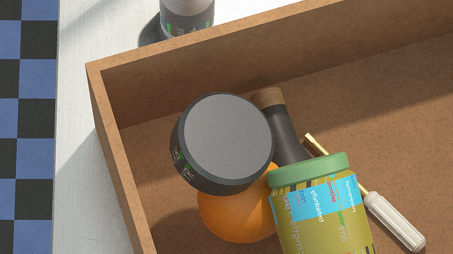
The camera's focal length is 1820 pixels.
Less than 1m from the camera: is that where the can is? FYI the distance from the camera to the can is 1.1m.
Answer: no
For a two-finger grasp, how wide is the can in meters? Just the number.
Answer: 0.06
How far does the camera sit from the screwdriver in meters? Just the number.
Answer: 1.19
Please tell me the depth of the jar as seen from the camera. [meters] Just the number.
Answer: 1.09
